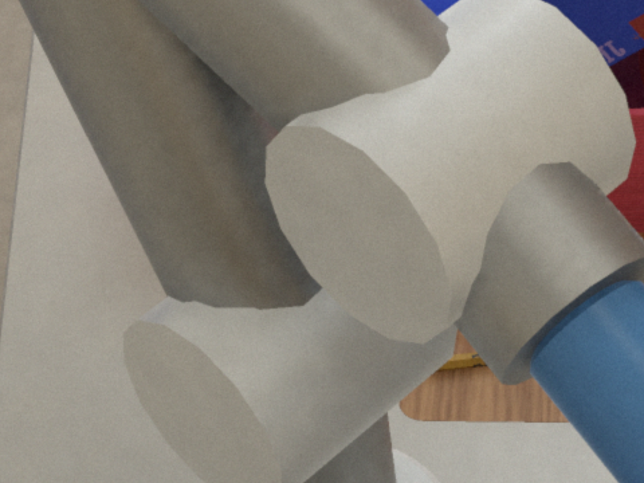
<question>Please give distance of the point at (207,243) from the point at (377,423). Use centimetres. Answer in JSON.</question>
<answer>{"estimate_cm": 11}</answer>
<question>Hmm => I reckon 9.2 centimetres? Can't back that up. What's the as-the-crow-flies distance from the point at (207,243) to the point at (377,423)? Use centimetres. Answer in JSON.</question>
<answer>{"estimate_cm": 11}</answer>
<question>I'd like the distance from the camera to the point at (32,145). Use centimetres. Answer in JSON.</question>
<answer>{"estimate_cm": 110.9}</answer>
